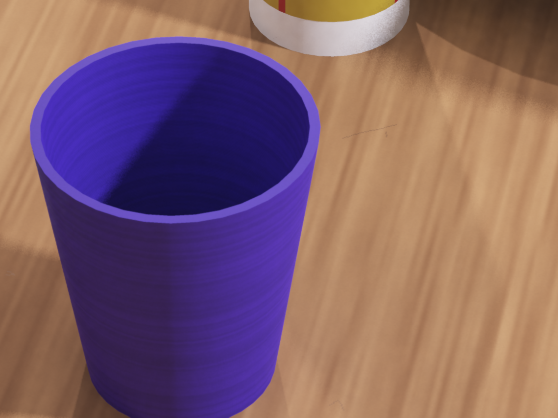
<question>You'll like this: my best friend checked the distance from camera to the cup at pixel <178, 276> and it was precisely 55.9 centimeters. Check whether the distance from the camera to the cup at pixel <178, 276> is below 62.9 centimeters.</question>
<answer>yep</answer>
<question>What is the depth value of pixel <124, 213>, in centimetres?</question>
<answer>approximately 54.8 centimeters</answer>
